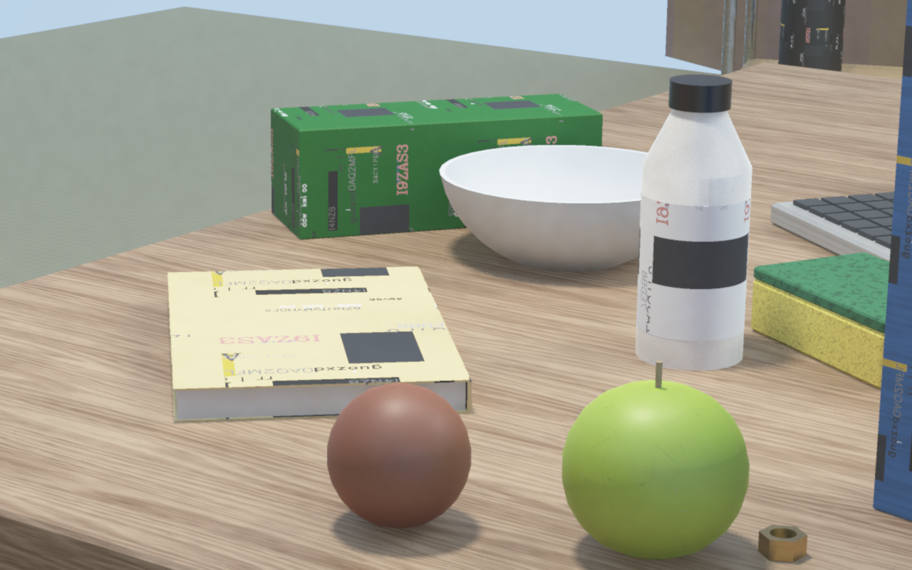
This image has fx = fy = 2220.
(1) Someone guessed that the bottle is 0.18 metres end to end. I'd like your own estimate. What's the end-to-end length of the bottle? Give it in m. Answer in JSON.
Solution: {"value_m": 0.142}
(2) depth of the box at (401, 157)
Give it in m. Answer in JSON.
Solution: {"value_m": 1.308}
